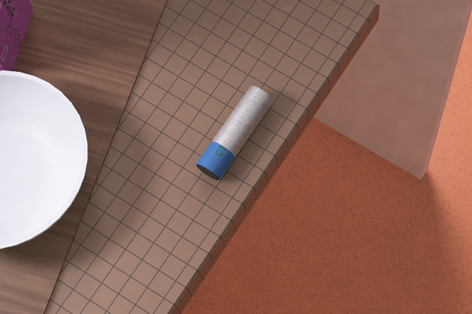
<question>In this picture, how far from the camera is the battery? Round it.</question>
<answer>72 cm</answer>
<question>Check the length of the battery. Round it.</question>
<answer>7 cm</answer>
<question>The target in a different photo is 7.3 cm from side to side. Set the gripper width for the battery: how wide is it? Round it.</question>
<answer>2 cm</answer>
